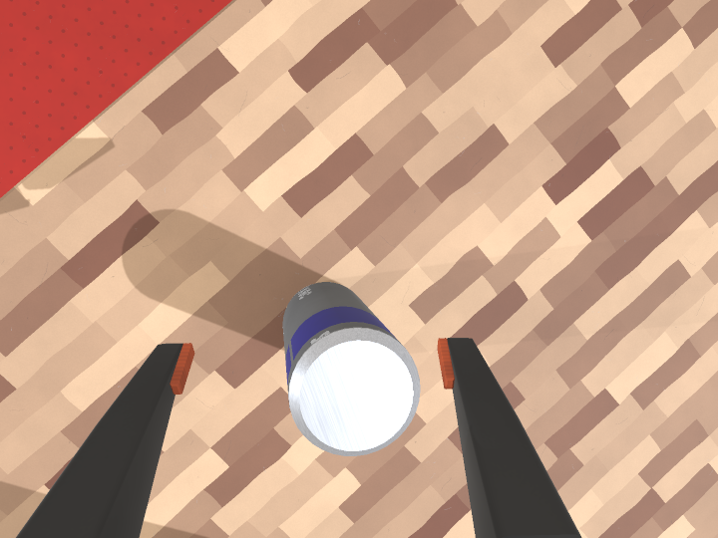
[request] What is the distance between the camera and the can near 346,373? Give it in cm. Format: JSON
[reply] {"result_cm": 20.7}
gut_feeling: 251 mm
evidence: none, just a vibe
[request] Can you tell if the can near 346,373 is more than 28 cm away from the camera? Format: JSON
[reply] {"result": false}
